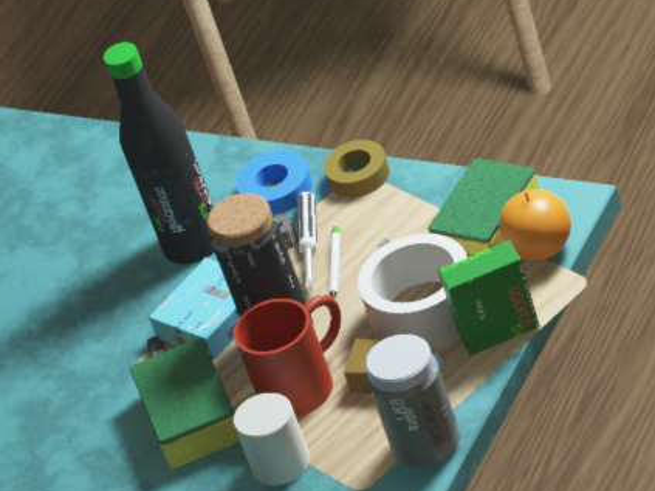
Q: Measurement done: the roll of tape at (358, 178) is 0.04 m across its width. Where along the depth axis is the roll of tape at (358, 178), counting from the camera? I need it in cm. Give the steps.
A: True size = 4.0 cm, as given
Opposite edges: (326, 178), (385, 159)
Size in the image = √((385 − 326)² + (178 − 159)²) = 62 px
Focal length ≈ 3200 px
Depth = focal length × true size / size in the image = 3200 × 4.0 / 62 = 206.5 cm
